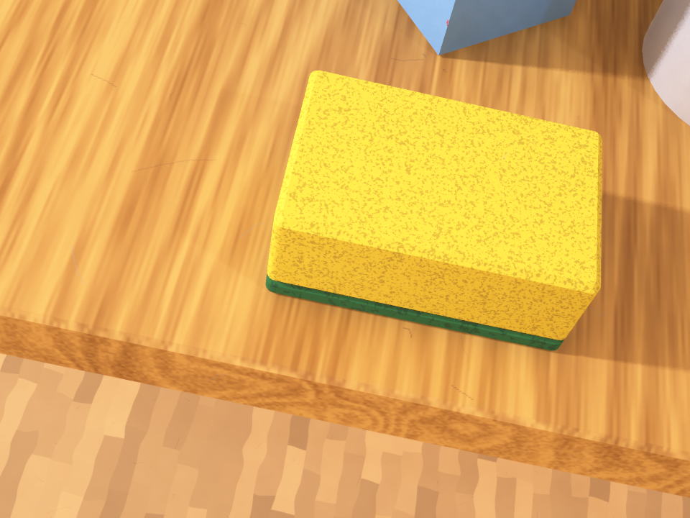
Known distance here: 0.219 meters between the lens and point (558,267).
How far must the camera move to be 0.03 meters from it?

That would be 0.189 meters.

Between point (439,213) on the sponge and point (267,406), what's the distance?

Taking depth into account, point (439,213) on the sponge and point (267,406) are 0.07 meters apart.

